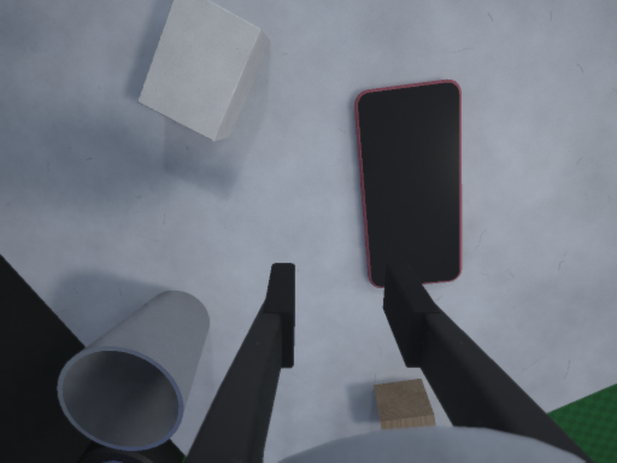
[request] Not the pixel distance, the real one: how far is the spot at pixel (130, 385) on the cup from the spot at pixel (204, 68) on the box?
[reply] 22.3 centimetres.
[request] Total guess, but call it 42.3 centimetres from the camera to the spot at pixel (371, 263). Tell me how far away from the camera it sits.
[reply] 28.6 centimetres.
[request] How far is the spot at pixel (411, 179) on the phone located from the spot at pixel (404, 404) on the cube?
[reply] 17.6 centimetres.
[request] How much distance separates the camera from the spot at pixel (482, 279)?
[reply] 29.5 centimetres.
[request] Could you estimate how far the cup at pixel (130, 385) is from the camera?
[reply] 27.7 centimetres.
